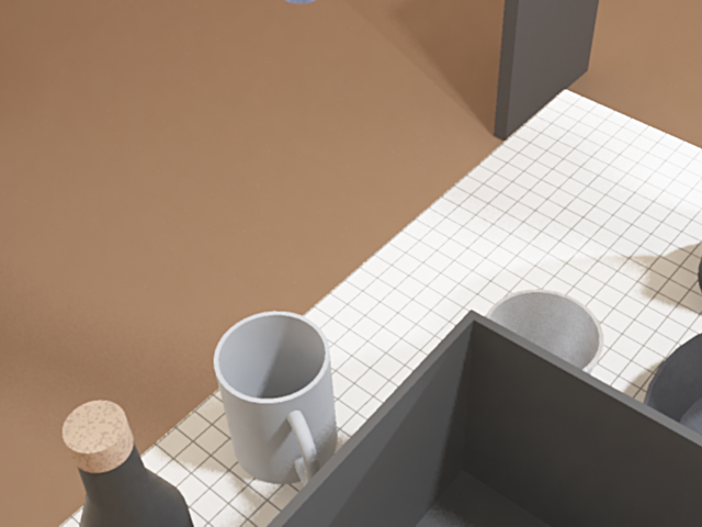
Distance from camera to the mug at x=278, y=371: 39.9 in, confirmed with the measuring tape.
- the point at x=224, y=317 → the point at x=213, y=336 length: 2.7 in
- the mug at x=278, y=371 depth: 39.9 in
